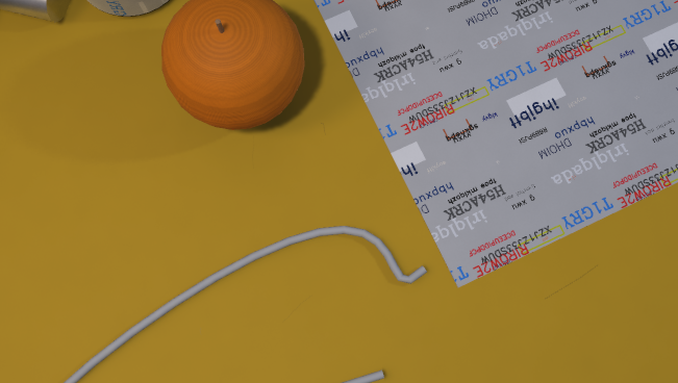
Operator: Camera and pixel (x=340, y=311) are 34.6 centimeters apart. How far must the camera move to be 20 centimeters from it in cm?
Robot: 14.6 centimeters
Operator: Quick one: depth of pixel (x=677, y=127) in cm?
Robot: about 35.9 centimeters
